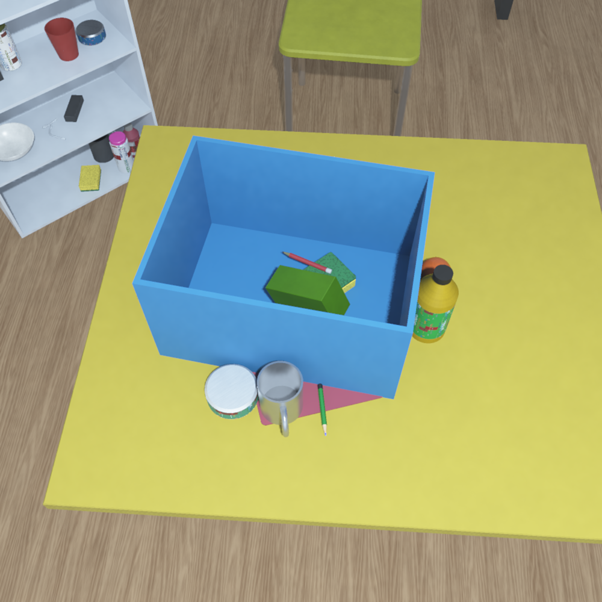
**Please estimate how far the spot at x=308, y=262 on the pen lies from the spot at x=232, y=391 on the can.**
277 mm

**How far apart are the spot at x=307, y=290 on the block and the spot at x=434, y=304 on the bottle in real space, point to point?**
200 mm

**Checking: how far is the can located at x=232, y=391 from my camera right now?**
1060 mm

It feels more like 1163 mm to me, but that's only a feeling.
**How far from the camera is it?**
1060 mm

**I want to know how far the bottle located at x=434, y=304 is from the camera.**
1049 mm

